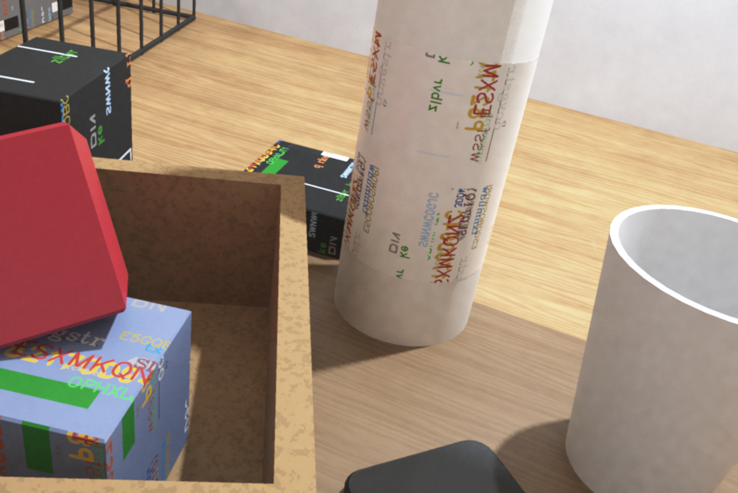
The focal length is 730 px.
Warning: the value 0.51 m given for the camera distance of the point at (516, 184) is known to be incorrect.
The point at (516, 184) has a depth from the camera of 0.57 m.
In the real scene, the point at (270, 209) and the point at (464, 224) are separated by 0.09 m, point to point.
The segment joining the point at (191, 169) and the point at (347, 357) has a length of 0.12 m.
